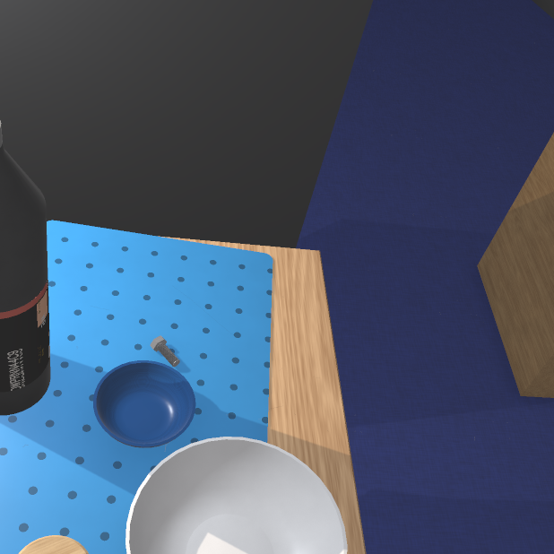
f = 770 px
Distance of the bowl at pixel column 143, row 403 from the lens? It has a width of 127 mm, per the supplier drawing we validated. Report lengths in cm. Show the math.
Actual size ≈ 12.7 cm (as stated)
Opposite edges: (93, 404), (194, 404)
Size in the image = 194 − 93 = 101 px
Depth = focal length × actual size / size in the image = 770 × 12.7 / 101 = 96.8 cm
